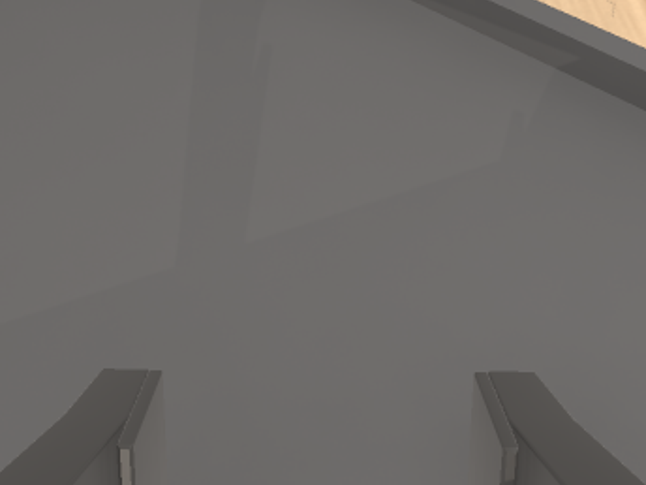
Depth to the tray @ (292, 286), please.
19 cm.

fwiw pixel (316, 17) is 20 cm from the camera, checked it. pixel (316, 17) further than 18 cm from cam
Yes.

